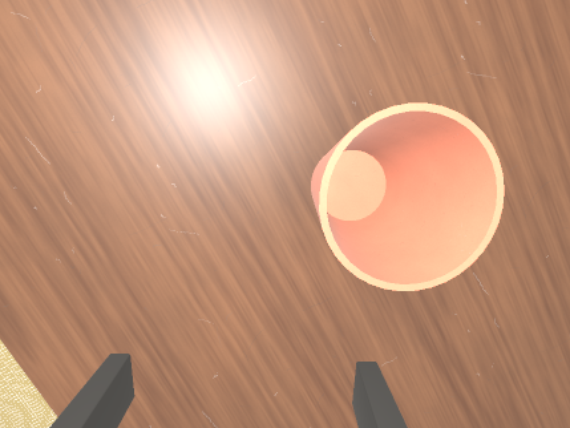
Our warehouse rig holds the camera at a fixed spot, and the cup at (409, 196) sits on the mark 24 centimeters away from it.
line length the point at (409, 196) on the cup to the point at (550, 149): 14.5 centimeters
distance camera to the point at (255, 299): 28.4 centimeters
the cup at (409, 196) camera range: 24 centimeters
